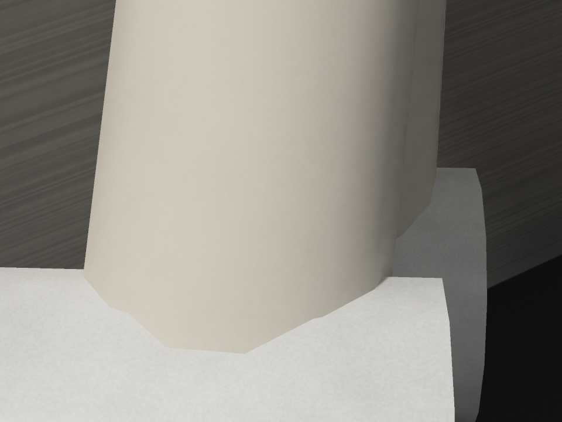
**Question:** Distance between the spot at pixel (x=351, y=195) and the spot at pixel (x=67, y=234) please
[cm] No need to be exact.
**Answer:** 26

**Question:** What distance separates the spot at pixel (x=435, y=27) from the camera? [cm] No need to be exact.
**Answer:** 35

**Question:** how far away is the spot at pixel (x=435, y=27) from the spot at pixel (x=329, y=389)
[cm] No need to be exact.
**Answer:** 16

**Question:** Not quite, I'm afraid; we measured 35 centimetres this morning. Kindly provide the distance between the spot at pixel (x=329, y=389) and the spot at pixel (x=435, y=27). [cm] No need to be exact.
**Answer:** 35

